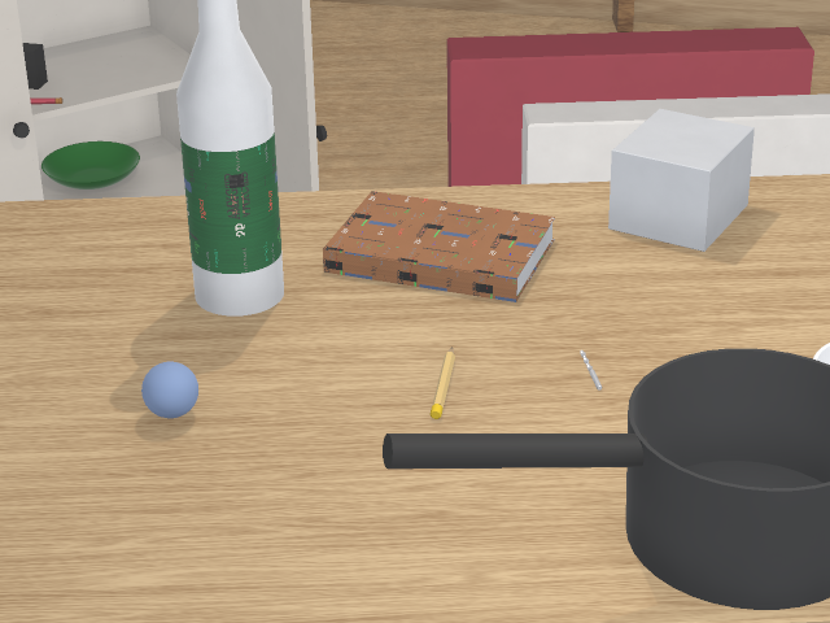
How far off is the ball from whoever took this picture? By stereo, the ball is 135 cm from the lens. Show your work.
Distance ≈ 135.0 cm (from the question)
So the depth is 135.0 cm.
